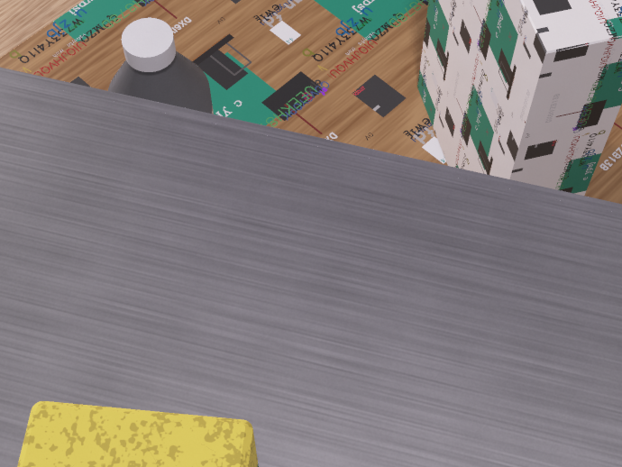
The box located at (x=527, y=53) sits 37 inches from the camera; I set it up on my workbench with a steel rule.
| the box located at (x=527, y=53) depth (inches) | 37 |
